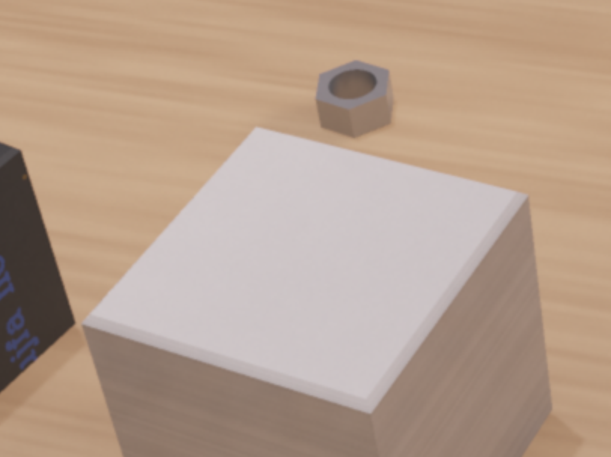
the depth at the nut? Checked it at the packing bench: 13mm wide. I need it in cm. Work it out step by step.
Actual size ≈ 1.3 cm, as given
Endpoints: (316, 105), (392, 93)
Size in the image = sqrt((392 - 316)^2 + (105 - 93)^2) = 77 px
Focal length ≈ 2050 px
Depth = focal length * actual size / size in the image = 2050 * 1.3 / 77 = 34.6 cm
